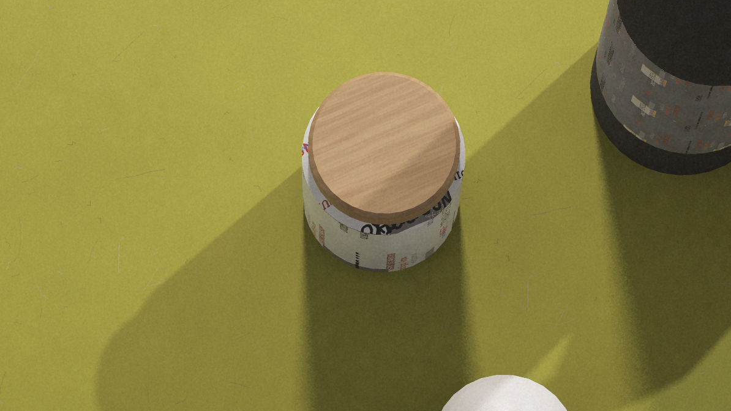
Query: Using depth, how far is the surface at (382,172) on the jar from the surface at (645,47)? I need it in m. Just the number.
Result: 0.14
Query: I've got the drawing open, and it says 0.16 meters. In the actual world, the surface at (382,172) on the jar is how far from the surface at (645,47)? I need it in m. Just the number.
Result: 0.16
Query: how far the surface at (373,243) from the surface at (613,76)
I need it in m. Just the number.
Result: 0.16
